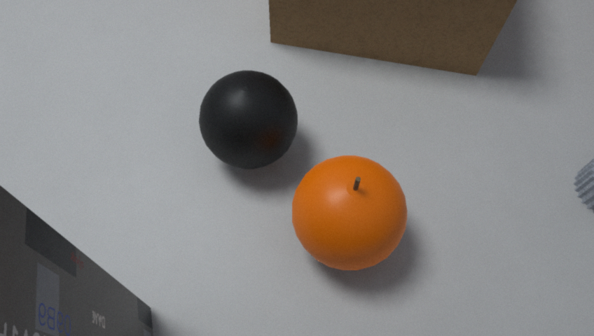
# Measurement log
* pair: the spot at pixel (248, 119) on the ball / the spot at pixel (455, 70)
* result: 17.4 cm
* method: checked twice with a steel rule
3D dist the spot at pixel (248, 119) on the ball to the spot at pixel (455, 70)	17.4 cm.
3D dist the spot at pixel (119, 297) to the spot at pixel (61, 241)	5.8 cm.
